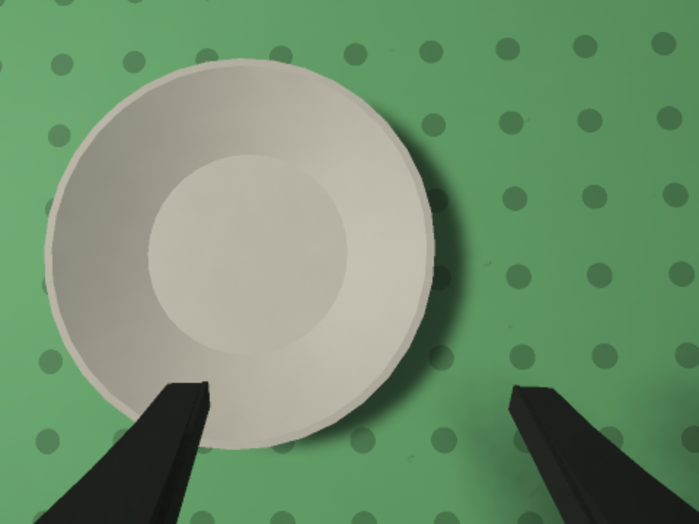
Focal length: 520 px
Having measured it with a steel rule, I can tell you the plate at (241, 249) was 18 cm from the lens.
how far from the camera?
18 cm
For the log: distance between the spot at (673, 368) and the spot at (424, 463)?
9 cm
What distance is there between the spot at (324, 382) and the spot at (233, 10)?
13.9 cm
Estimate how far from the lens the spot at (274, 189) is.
18.2 cm
